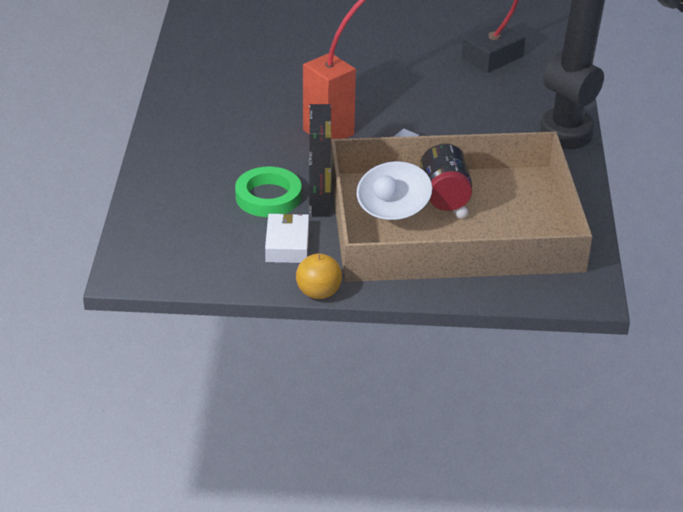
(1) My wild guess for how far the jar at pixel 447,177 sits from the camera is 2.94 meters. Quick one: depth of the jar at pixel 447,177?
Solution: roughly 2.44 meters
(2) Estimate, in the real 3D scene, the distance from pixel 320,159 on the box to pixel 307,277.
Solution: roughly 0.23 meters
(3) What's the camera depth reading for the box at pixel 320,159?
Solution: roughly 2.43 meters
